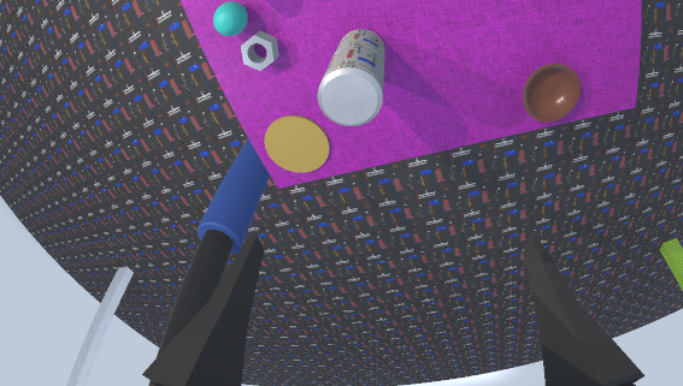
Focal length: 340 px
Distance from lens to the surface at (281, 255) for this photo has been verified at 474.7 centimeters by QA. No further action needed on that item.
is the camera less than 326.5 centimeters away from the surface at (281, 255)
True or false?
false
